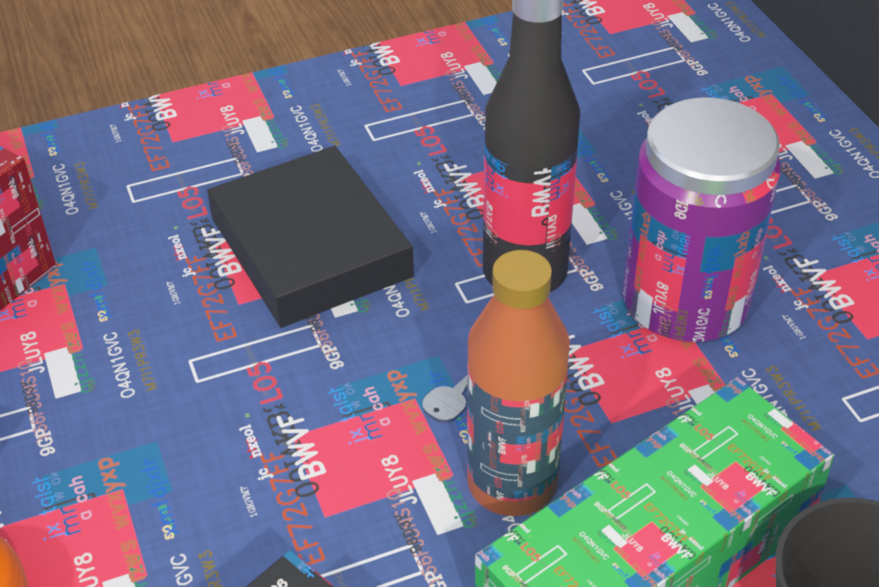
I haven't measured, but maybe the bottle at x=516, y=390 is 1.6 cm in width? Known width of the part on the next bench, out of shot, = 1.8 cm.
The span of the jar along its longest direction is 15.9 cm.
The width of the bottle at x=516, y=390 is 5.4 cm.
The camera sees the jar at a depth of 81.1 cm.
